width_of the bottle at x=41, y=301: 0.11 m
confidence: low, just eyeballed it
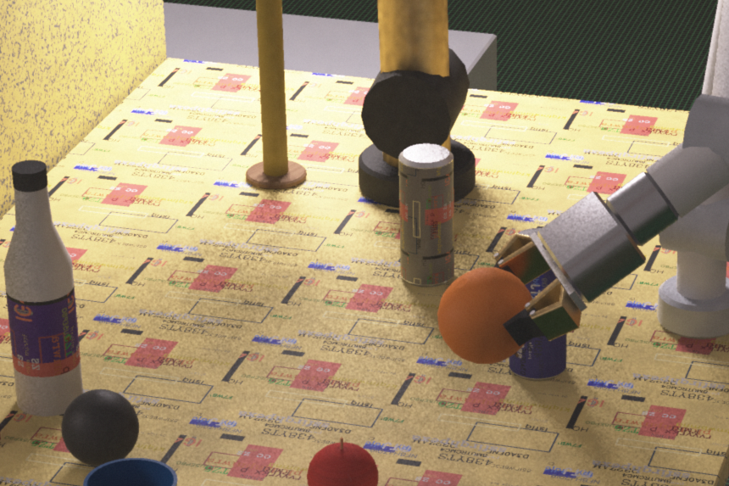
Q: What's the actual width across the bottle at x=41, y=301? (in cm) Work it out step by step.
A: Distance ≈ 221.7 cm
Edge pixels: (6, 291), (74, 284)
Span in the image = √((74 − 6)² + (291 − 284)²) = 68 px
Focal length ≈ 2520 px
Real span = distance × span in the image / focal length = 221.7 × 68 / 2520 = 6.0 cm
